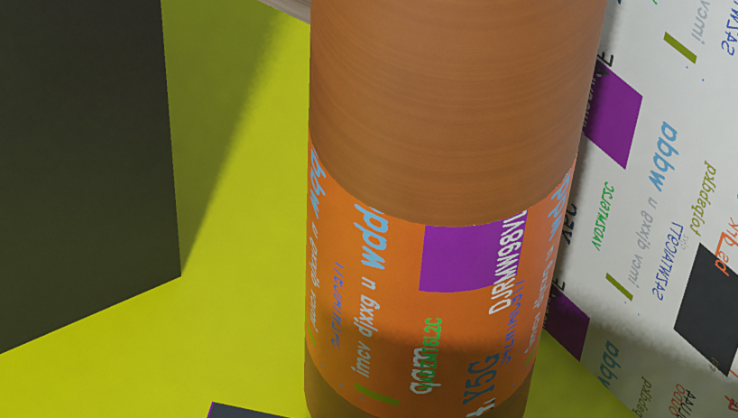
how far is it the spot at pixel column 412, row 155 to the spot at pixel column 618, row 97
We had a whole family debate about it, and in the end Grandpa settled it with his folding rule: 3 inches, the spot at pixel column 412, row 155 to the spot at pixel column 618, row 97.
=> 3 inches
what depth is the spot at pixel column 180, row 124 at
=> 22.5 inches
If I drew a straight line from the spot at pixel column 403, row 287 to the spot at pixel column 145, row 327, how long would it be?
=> 5 inches
